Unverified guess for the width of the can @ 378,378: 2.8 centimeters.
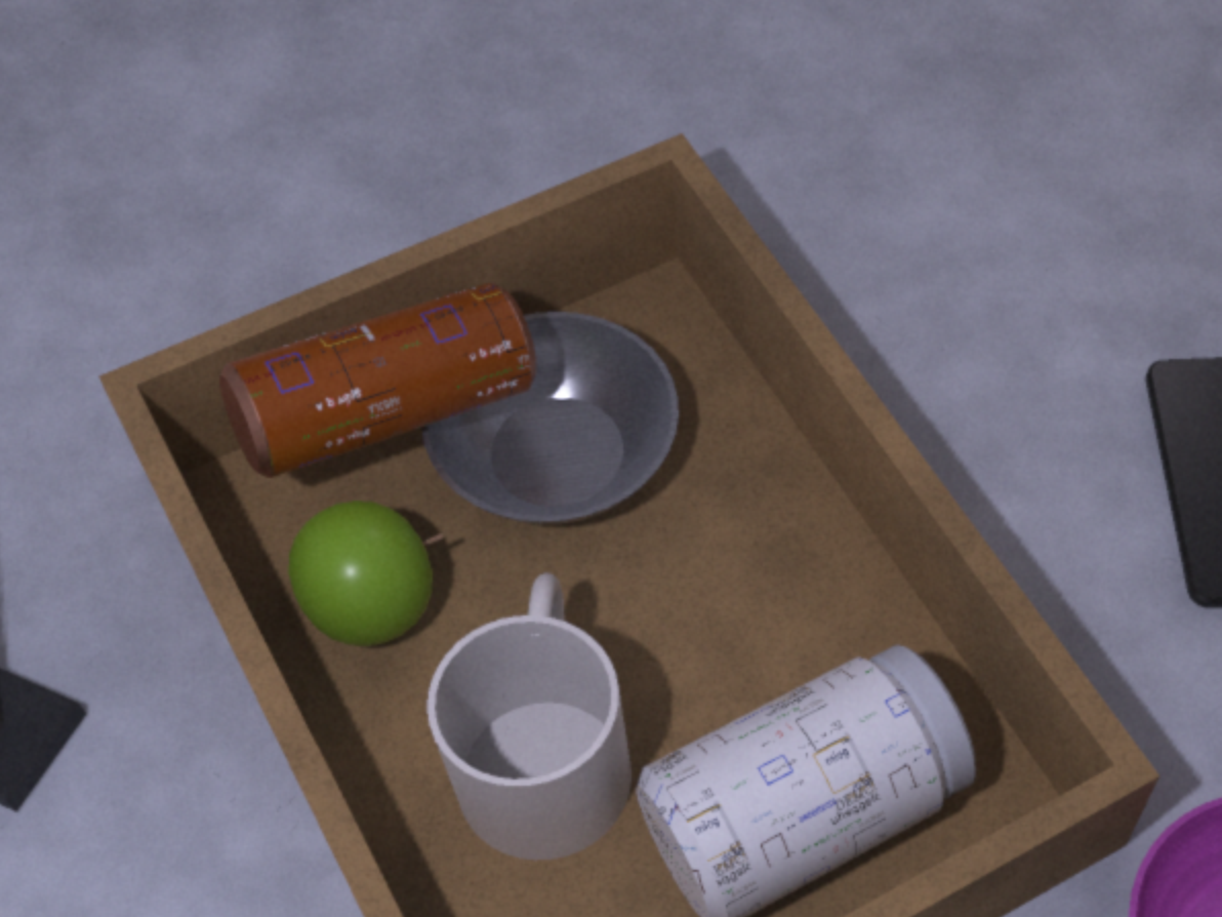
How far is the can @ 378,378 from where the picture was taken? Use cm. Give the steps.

Physical size ≈ 5.1 cm
Edge pixels: (361, 323), (398, 434)
Apparent size = √((398 − 361)² + (434 − 323)²) = 117 px
Focal length ≈ 1770 px
Distance = focal length × physical size / apparent size = 1770 × 5.1 / 117 = 77.2 cm
